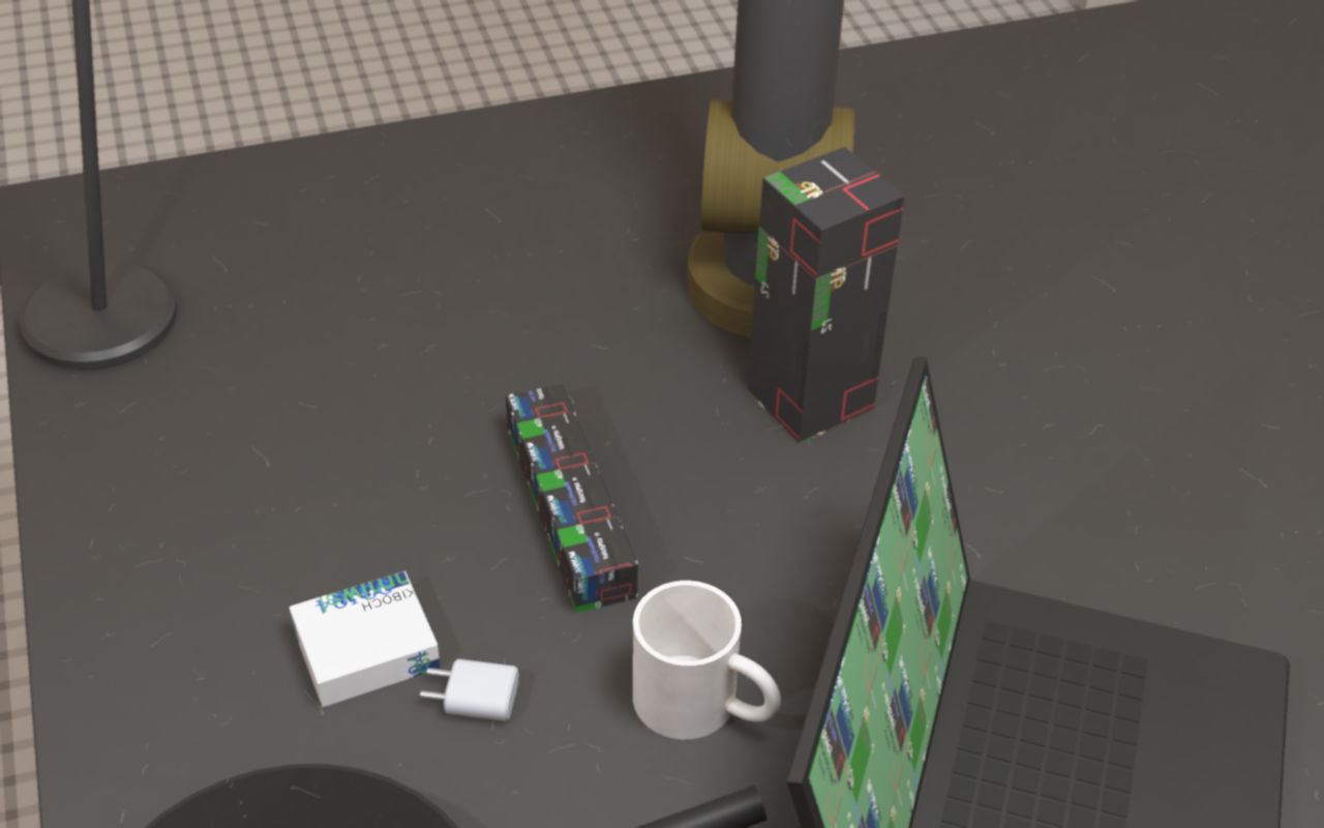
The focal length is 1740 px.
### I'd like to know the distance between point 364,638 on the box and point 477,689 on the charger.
about 3.4in

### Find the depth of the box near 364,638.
about 45.9in

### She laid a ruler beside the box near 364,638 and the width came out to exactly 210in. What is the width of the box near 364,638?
That 210in doesn't fit this picture. I'd estimate 3.3in.

